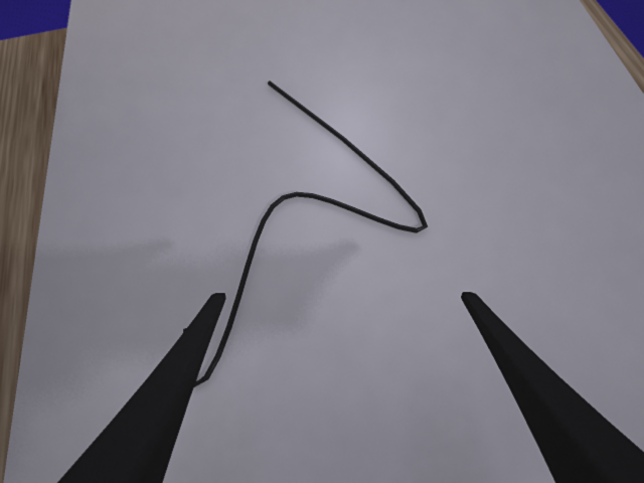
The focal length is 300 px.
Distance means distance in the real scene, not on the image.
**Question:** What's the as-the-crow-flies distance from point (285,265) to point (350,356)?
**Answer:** roughly 6.7 centimeters

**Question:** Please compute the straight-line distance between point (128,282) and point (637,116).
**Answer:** roughly 37.8 centimeters

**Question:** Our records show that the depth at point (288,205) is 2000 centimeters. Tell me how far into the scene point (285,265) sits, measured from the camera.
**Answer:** roughly 19.1 centimeters

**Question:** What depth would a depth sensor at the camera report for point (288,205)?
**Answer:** I think there's been a mix-up: it looks like 20.4 centimeters, not 2000 centimeters.

